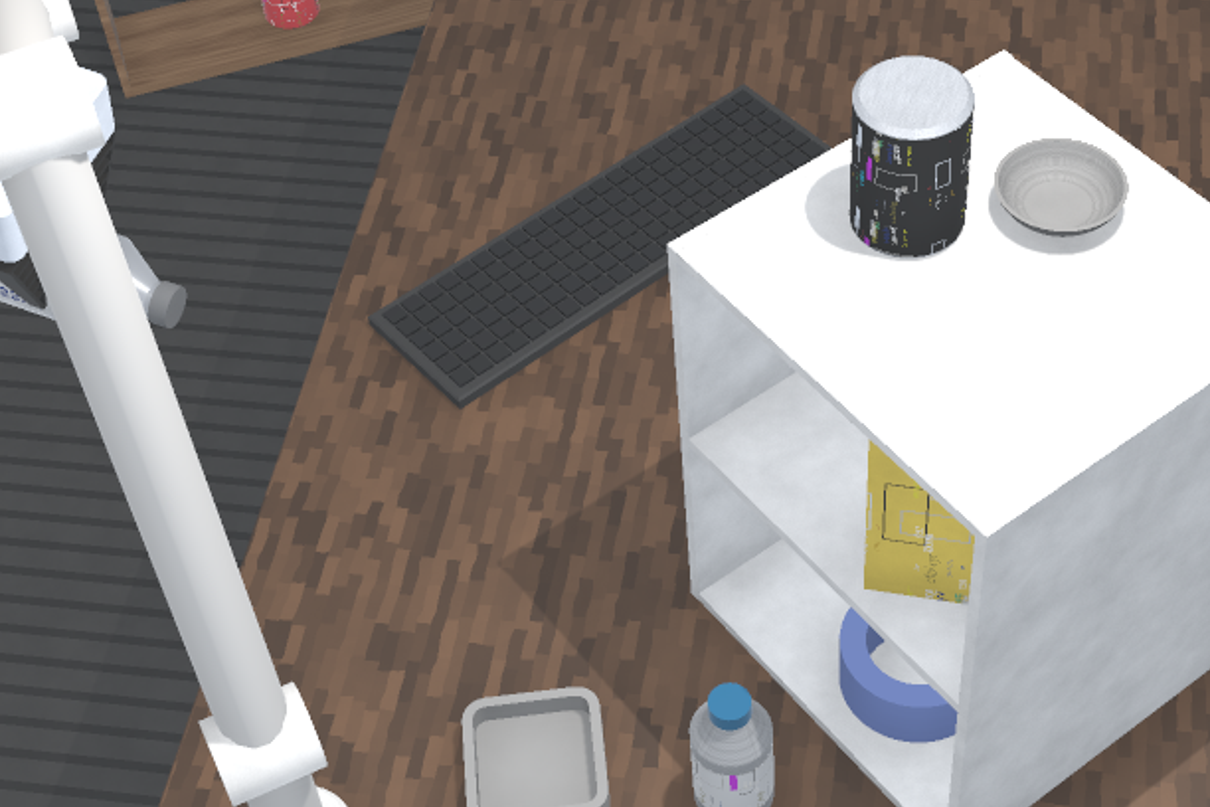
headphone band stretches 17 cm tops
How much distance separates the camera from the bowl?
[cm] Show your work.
True span ≈ 8.4 cm
Edge pixels: (995, 187), (1127, 187)
Apparent span = 1127 - 995 = 132 px
Focal length ≈ 2170 px
Distance from the camera = focal length · true span / apparent span = 2170 · 8.4 / 132 = 138.1 cm
